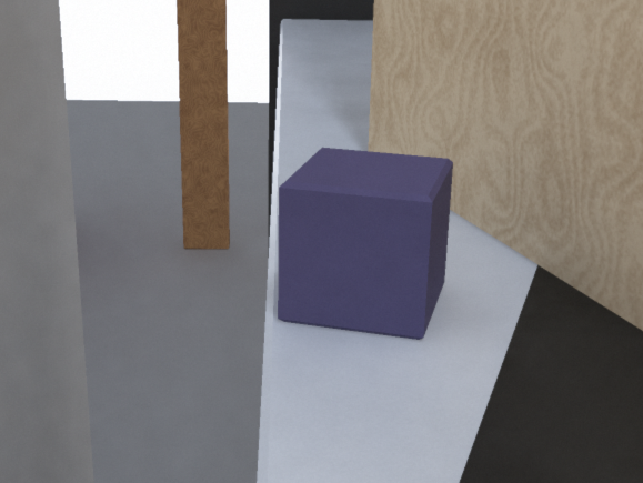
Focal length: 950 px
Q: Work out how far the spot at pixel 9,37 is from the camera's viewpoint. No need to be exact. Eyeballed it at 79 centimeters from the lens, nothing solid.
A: 66 centimeters
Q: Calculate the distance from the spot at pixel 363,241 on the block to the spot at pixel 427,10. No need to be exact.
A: 13 centimeters
